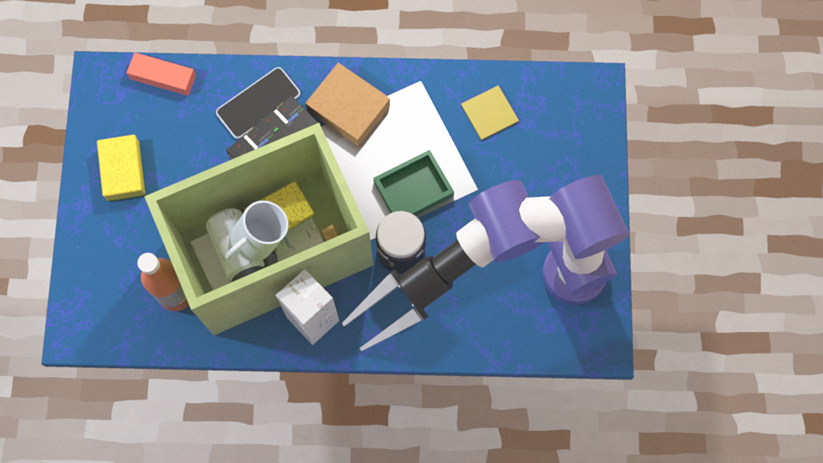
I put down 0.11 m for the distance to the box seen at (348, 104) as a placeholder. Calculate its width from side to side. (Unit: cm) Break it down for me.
Depth ~ 211.5 cm
Opposite edges: (320, 84), (376, 123)
Span in the image = sqrt((376 - 320)**2 + (123 - 84)**2) = 68 px
Focal length ~ 1190 px
Physical span = depth * span in the image / focal length = 211.5 * 68 / 1190 = 12.1 cm
